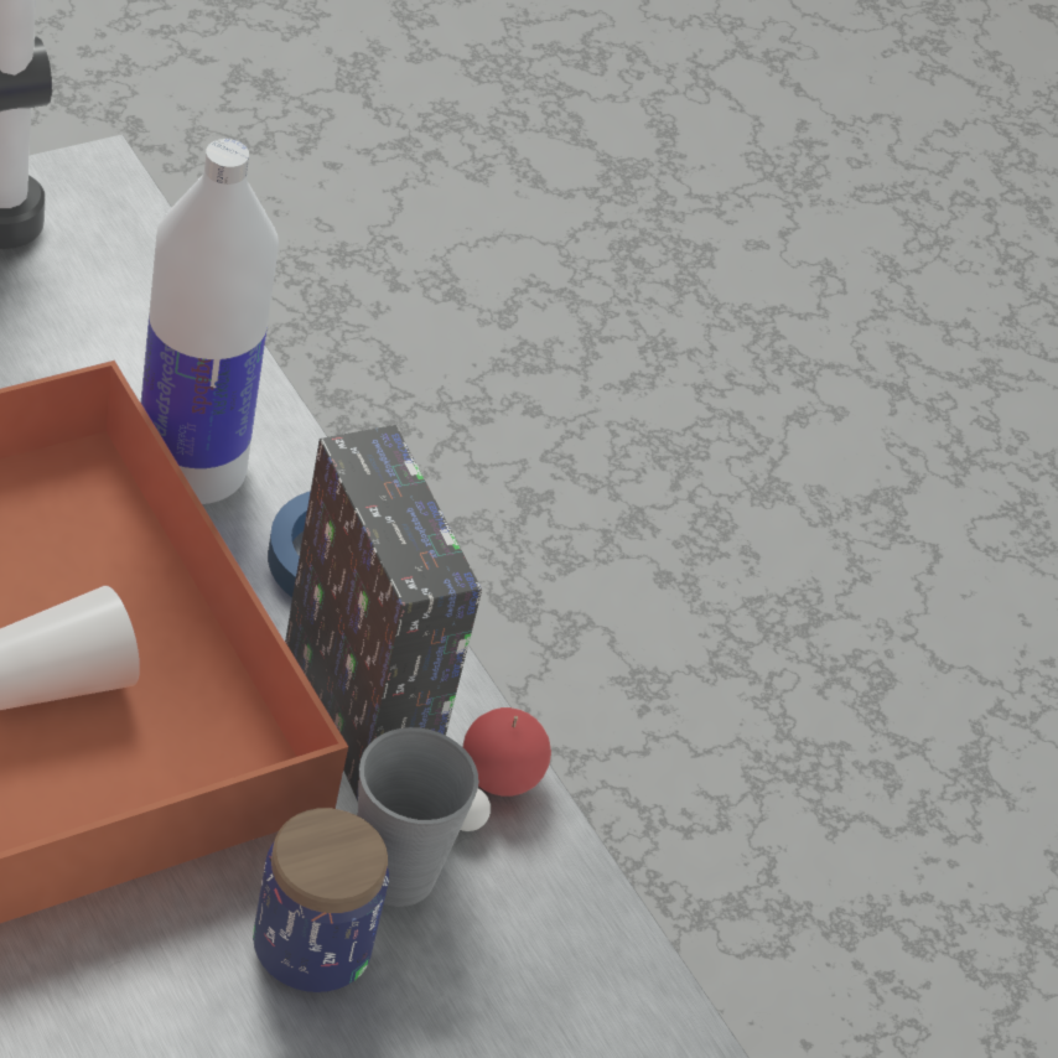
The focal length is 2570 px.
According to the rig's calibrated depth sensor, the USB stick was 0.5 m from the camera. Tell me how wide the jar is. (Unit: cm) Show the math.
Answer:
Distance from the camera ~ 164.0 cm
Edges: (262, 886), (380, 914)
Apparent size = sqrt((380 - 262)**2 + (914 - 886)**2) = 121 px
Physical size = distance from the camera * apparent size / focal length = 164.0 * 121 / 2570 = 7.7 cm
